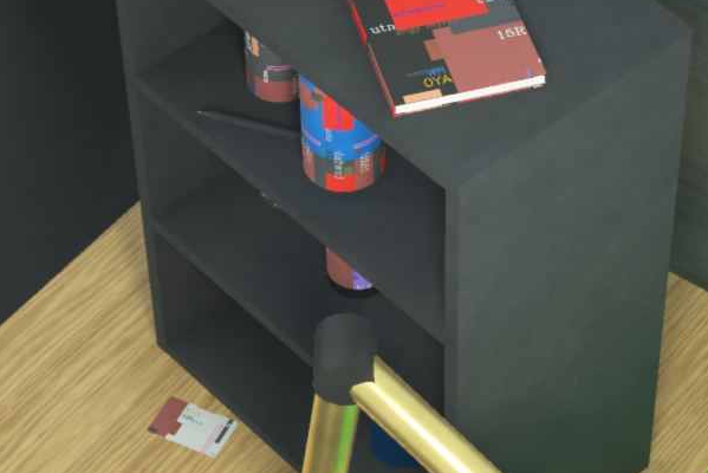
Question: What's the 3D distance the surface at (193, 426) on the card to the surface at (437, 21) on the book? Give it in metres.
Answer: About 0.71 m.

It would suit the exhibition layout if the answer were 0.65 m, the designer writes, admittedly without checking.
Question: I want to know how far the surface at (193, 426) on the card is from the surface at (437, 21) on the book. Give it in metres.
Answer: About 0.71 m.

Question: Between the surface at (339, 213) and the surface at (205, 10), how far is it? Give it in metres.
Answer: About 0.29 m.

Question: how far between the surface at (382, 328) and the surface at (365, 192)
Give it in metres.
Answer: About 0.21 m.

